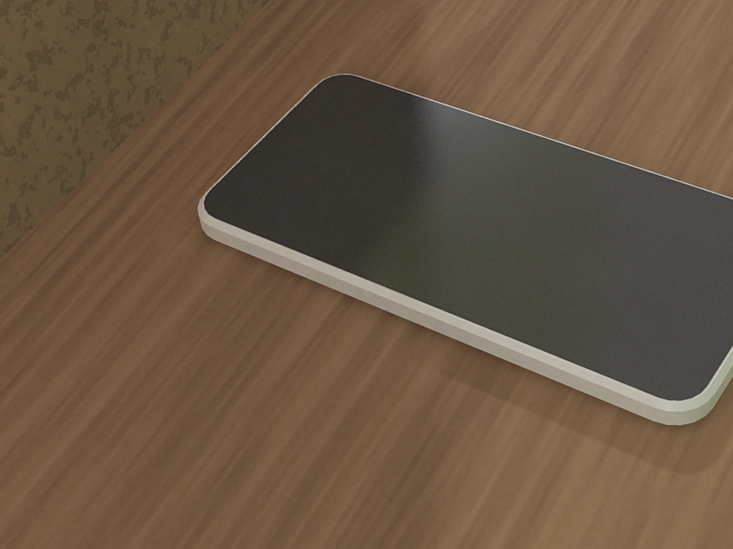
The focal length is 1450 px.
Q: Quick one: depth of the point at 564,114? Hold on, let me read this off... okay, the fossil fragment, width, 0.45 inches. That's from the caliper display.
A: It's roughly 16.7 inches from the lens.
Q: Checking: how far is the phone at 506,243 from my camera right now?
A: Maybe 14.9 inches.
